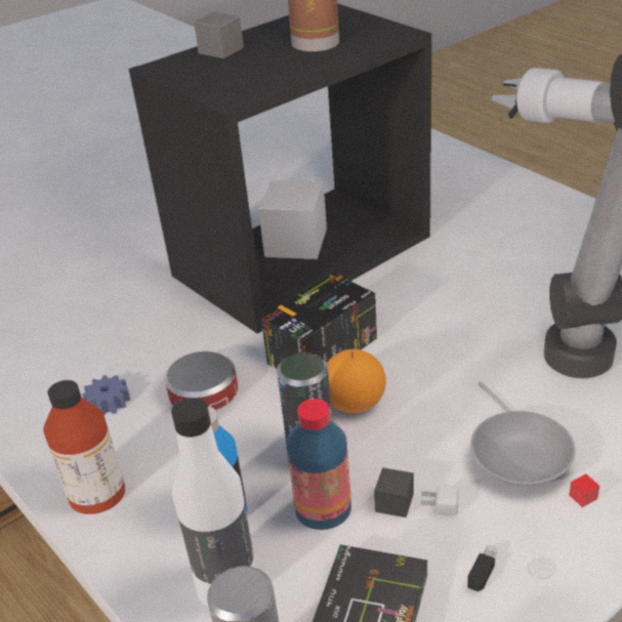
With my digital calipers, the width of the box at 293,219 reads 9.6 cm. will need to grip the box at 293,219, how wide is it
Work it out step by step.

True size = 9.6 cm, as given
So the width is 9.6 cm.
